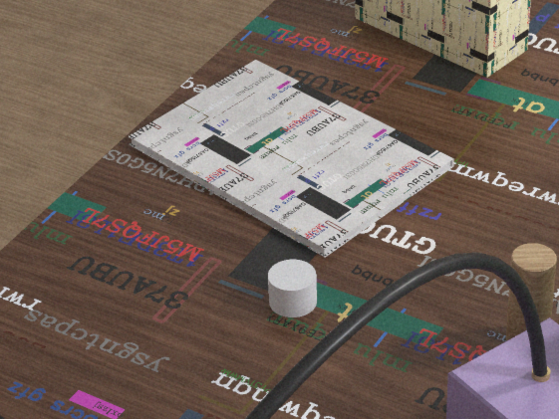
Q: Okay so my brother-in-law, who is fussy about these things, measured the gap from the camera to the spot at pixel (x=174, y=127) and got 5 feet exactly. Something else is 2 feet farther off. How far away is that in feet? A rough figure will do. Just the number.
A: 7
